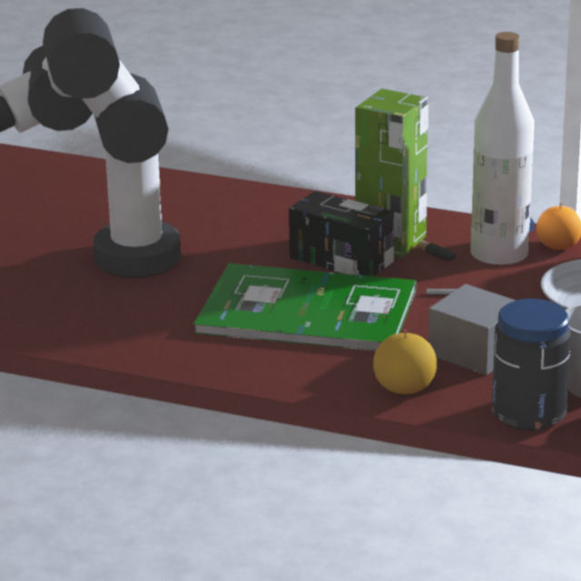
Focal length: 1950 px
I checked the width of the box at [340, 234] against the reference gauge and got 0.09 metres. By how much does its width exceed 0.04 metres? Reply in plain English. Going by the figure you gave, it's 0.05 metres.
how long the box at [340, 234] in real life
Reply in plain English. It's 0.13 metres long.
